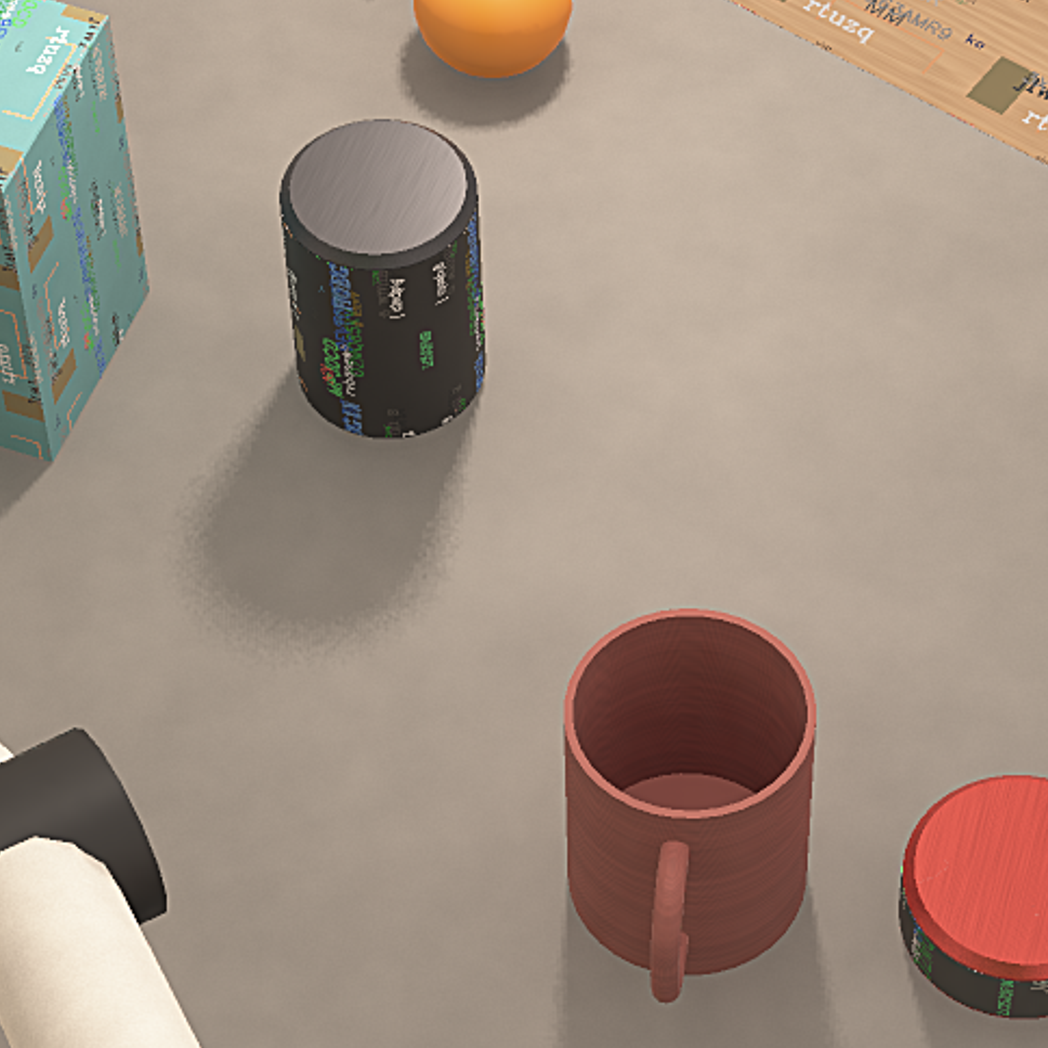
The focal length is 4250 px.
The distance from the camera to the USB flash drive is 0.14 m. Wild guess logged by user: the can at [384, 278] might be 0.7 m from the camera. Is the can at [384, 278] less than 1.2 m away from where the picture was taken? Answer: No.
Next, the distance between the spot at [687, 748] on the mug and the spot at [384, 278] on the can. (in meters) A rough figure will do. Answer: 0.2 m.
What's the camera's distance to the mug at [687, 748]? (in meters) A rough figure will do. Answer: 1.5 m.
